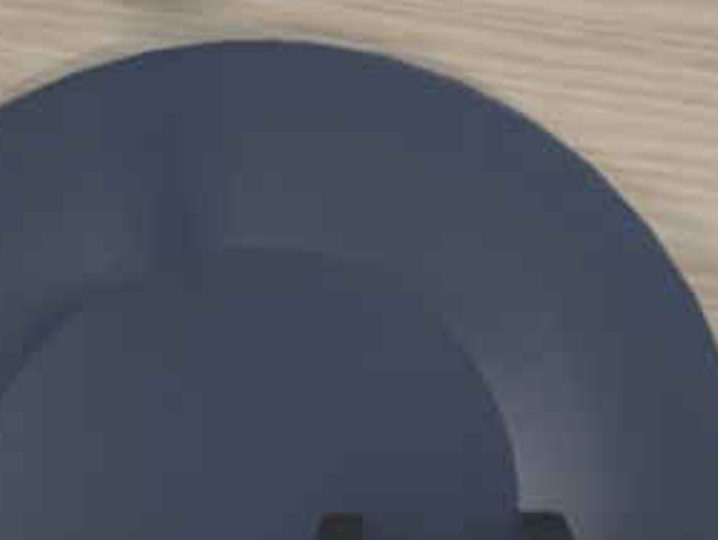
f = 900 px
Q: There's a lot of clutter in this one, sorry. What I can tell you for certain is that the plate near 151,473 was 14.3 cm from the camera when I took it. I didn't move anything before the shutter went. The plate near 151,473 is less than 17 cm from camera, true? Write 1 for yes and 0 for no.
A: 1
